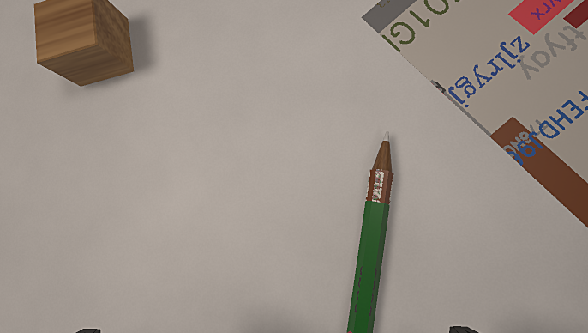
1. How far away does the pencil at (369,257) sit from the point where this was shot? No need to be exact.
0.15 meters
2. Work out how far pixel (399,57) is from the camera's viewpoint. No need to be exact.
0.17 meters
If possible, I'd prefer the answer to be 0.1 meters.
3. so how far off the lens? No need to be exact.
0.17 meters
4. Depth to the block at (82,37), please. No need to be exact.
0.16 meters
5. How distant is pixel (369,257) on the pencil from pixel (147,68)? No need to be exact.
0.13 meters
